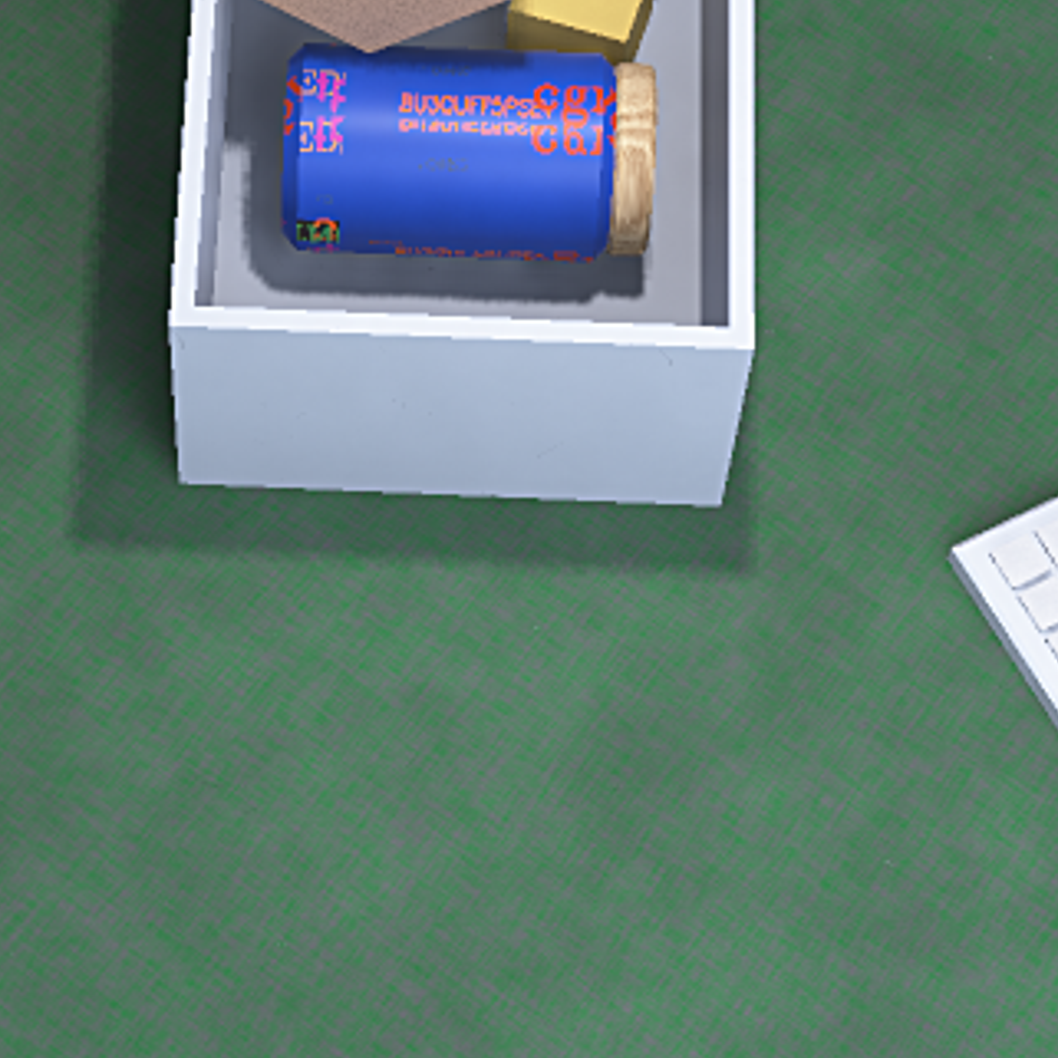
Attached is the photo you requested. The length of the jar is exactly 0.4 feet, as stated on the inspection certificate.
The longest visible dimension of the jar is 0.4 feet.
